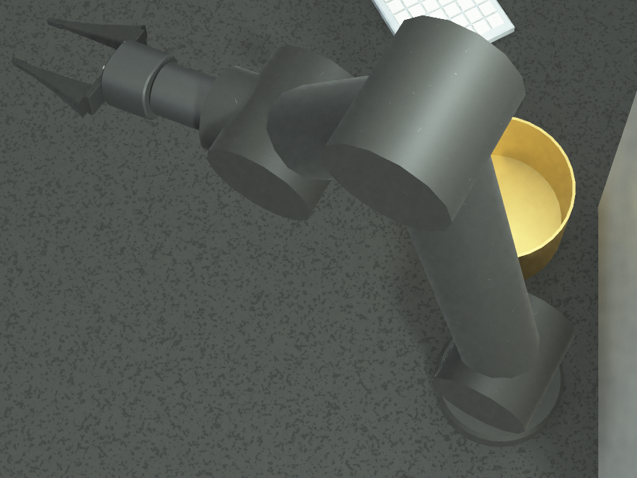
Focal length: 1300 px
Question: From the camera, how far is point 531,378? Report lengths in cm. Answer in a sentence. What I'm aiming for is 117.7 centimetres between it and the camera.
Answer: It's 126.1 centimetres away.

